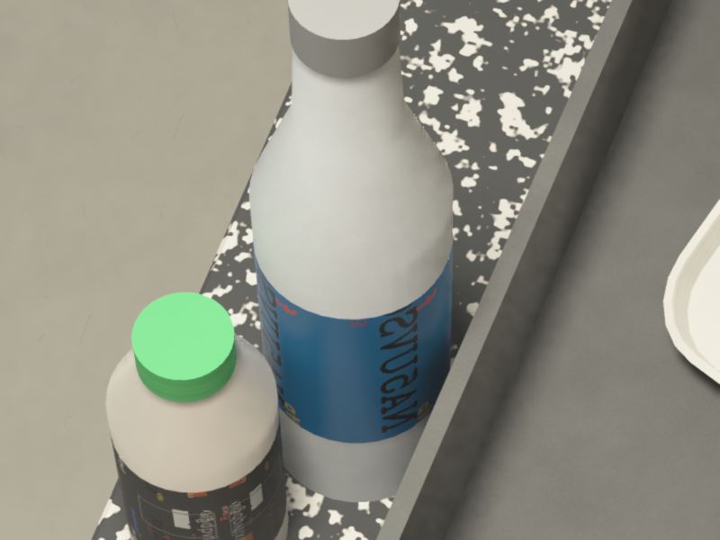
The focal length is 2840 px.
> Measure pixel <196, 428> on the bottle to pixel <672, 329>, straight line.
188 millimeters
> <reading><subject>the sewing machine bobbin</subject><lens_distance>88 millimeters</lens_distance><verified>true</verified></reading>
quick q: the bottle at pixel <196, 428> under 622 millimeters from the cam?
no
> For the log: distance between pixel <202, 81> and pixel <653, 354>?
1226 millimeters
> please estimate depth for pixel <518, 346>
945 millimeters
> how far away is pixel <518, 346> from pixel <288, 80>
1222 millimeters
